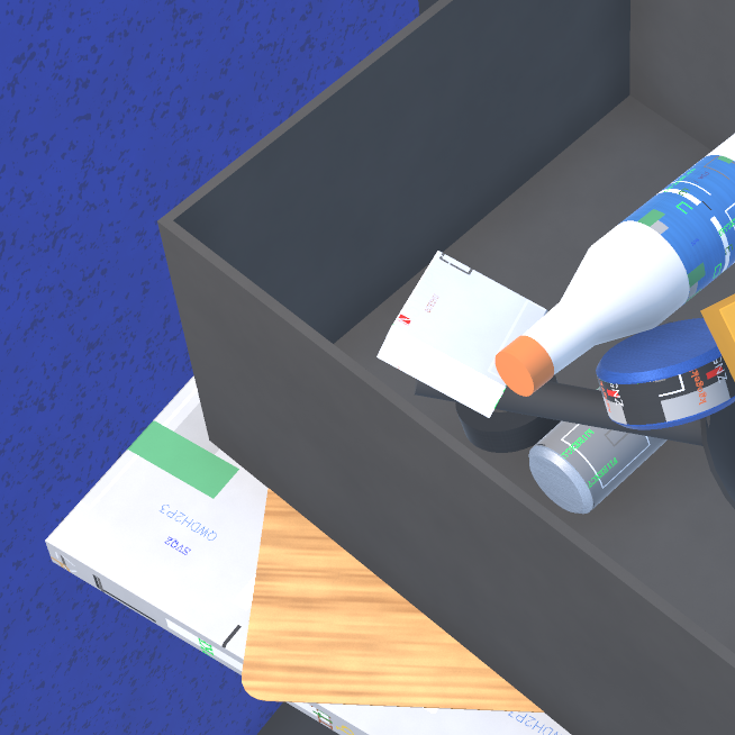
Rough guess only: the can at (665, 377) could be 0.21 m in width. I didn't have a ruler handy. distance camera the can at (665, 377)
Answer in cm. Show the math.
Actual size ~ 7.2 cm
Edges: (604, 399), (721, 357)
Size in pixels = sqrt((721 - 604)**2 + (399 - 357)**2) = 124 px
Focal length ~ 2540 px
Depth = focal length * actual size / size in pixels = 2540 * 7.2 / 124 = 147.5 cm
